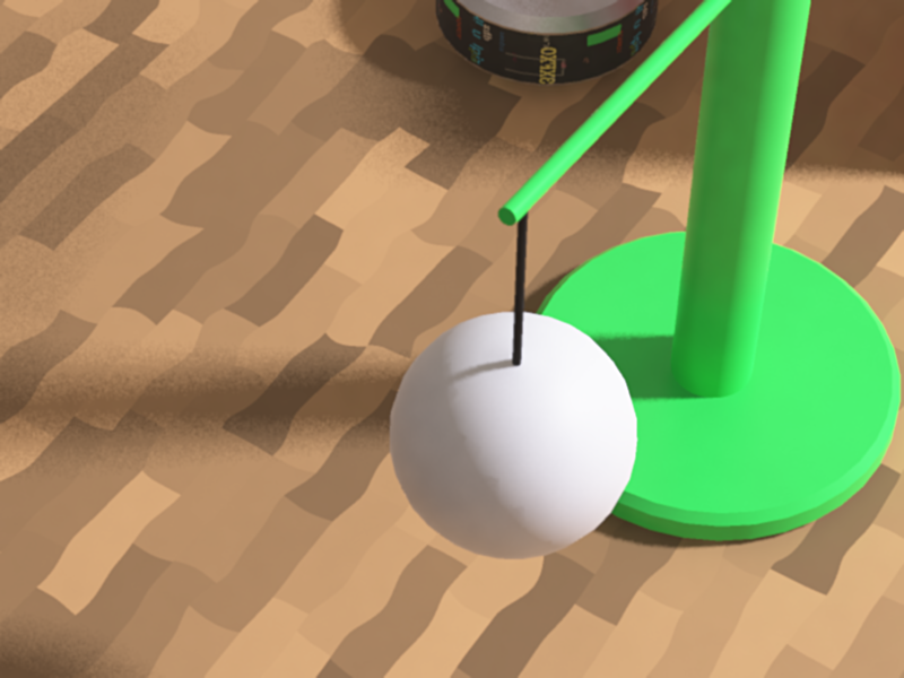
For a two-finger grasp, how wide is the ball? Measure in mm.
Width-wise, the ball comes in at 65 mm.

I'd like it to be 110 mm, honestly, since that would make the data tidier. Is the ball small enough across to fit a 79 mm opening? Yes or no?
yes

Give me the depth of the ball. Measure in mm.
The camera sees the ball at a depth of 649 mm.

